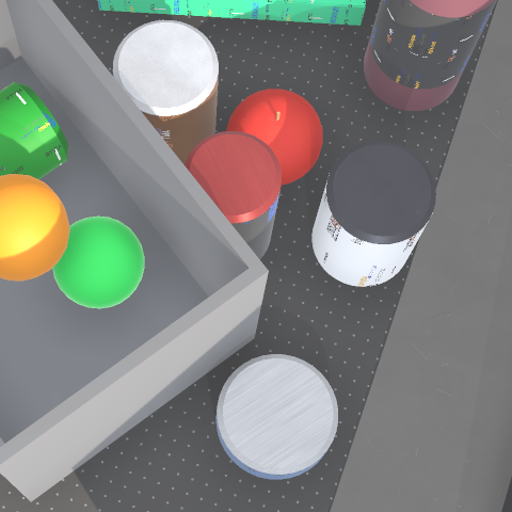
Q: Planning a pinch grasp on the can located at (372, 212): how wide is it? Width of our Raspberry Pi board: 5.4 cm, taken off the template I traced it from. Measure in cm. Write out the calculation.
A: Depth ≈ 82.7 cm
Opposite edges: (324, 190), (419, 237)
Size in the image = √((419 − 324)² + (237 − 190)²) = 106 px
Focal length ≈ 1230 px
True size = depth × size in the image ÷ focal length = 82.7 × 106 ÷ 1230 = 7.1 cm
